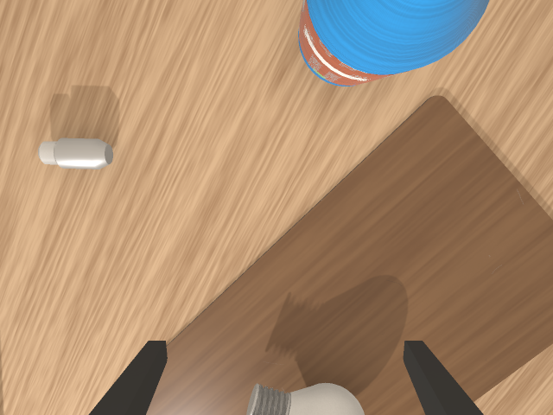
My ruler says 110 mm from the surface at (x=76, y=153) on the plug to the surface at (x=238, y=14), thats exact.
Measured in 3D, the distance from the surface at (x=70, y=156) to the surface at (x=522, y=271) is 259 mm.
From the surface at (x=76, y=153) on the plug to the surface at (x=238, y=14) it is 110 mm.
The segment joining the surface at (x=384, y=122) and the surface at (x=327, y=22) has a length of 114 mm.
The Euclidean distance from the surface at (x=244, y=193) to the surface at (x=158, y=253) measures 64 mm.
